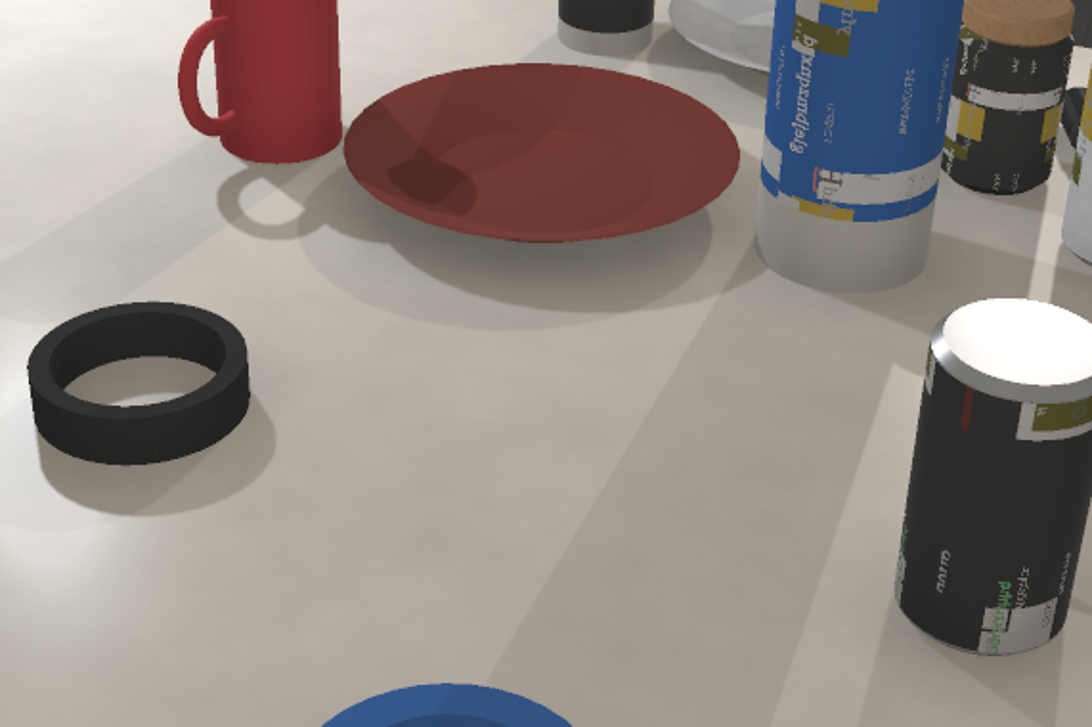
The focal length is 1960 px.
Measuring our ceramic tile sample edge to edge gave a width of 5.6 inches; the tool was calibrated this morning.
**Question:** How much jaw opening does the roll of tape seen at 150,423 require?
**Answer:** 3.6 inches

